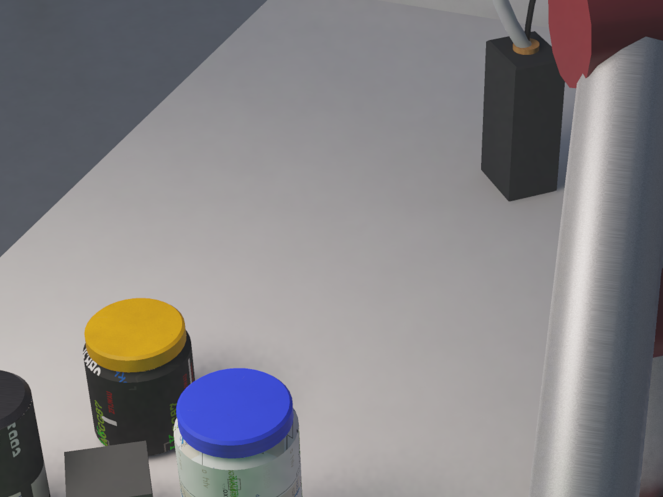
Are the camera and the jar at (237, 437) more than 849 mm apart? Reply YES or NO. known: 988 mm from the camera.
YES.
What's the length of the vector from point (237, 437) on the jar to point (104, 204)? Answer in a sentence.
It comes to 568 mm.
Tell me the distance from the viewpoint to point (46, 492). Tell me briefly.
Depth: 1110 mm.
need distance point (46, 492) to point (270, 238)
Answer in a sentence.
I get 417 mm.
